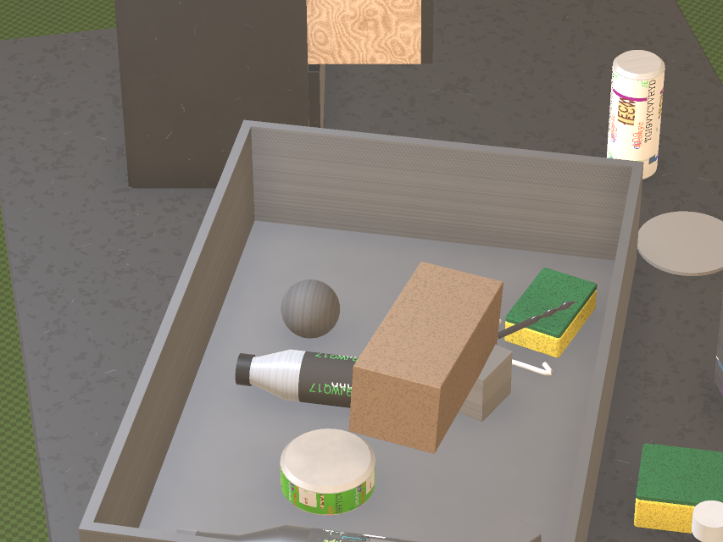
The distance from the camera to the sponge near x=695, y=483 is 7 ft.
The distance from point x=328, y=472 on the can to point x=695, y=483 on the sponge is 1 ft.
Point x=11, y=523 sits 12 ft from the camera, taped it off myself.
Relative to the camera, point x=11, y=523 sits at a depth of 12 ft.
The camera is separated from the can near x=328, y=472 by 8 ft.
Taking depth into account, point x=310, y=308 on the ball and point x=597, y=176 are 1 ft apart.
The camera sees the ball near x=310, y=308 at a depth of 8 ft.
